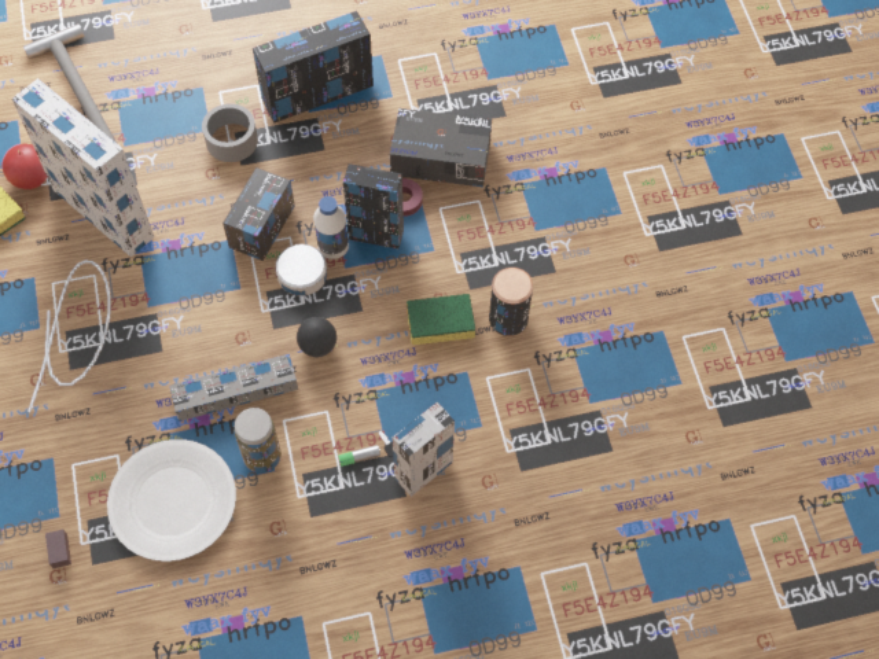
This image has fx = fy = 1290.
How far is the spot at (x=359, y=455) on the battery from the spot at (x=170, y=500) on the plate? 1 foot.
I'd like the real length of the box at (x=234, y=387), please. 0.6 feet.
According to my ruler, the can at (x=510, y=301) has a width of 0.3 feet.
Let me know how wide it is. 0.3 feet.
